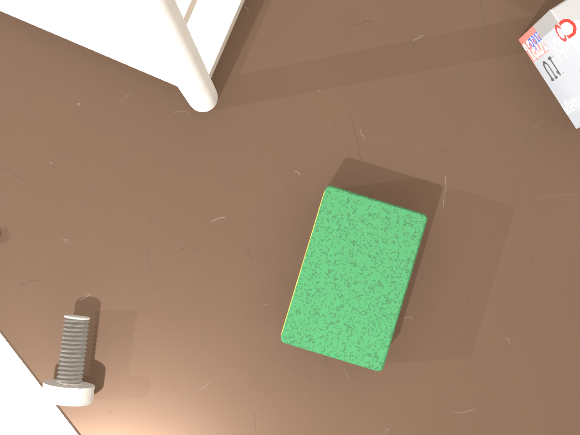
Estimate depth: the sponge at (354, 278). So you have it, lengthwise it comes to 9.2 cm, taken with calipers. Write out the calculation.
True span = 9.2 cm (as stated)
Edge pixels: (330, 357), (377, 199)
Span in pixels = sqrt((377 - 330)^2 + (357 - 199)^2) = 165 px
Focal length ≈ 940 px
Depth = focal length * true span / span in pixels = 940 * 9.2 / 165 = 52.4 cm
